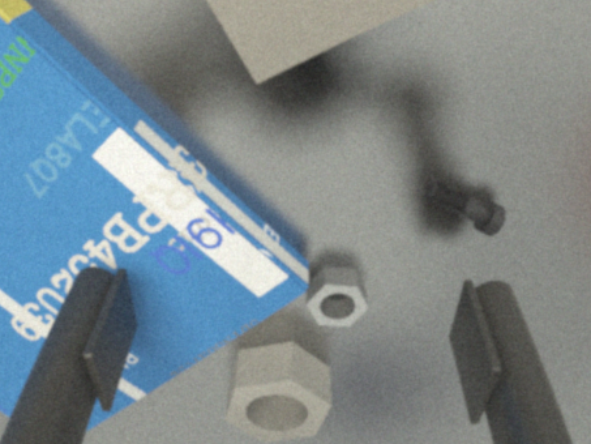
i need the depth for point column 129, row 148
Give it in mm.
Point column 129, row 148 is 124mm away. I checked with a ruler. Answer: 124 mm.
